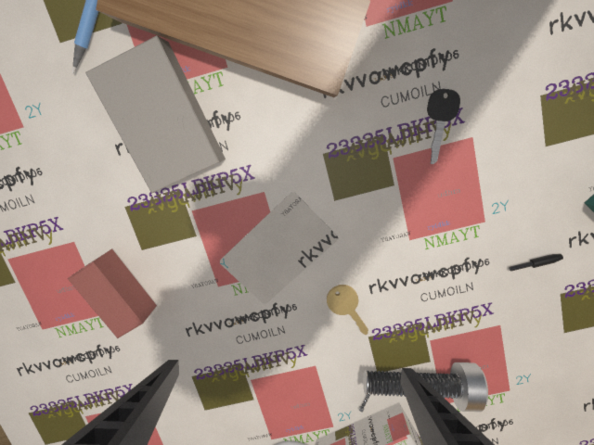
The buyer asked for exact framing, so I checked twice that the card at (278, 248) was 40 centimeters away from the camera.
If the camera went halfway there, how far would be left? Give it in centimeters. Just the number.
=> 20
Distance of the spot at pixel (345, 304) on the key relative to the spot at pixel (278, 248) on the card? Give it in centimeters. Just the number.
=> 9.3
